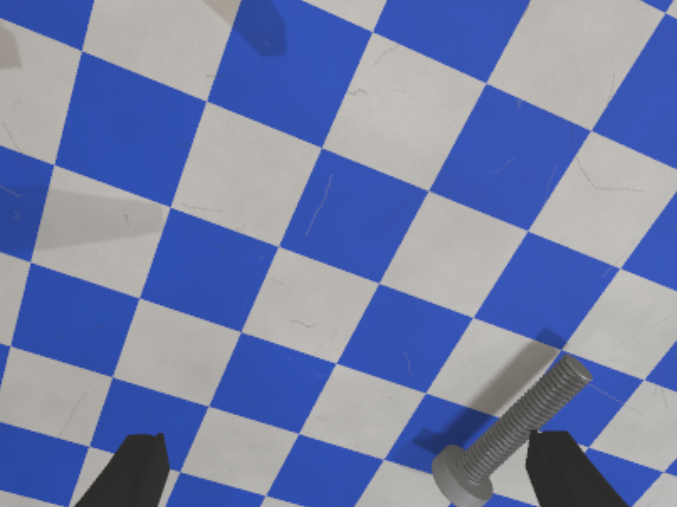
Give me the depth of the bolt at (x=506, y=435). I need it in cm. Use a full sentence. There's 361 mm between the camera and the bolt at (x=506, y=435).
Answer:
The bolt at (x=506, y=435) has a depth from the camera of 36.1 cm.
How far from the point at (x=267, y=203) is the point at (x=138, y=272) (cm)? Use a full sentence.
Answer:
A straight line from the point at (x=138, y=272) to the point at (x=267, y=203) would be 8.6 cm long.
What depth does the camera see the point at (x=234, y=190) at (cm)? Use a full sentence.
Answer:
Seen from the camera, the point at (x=234, y=190) lies at a depth of 30.8 cm.
